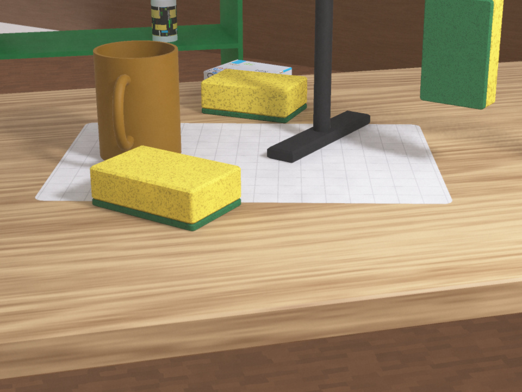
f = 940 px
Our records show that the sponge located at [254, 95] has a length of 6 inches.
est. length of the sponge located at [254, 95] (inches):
6
